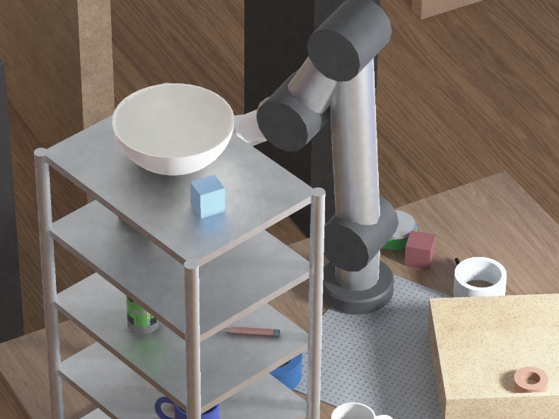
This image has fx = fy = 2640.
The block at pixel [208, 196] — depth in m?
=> About 3.96 meters
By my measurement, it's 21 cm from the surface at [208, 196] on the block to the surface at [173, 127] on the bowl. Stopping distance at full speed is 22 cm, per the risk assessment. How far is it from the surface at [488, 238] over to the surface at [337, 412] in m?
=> About 0.62 meters
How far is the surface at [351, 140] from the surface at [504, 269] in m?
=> About 0.43 meters
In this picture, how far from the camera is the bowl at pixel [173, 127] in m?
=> About 4.09 meters
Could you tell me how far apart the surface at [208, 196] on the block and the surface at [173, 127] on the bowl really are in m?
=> 0.21 meters
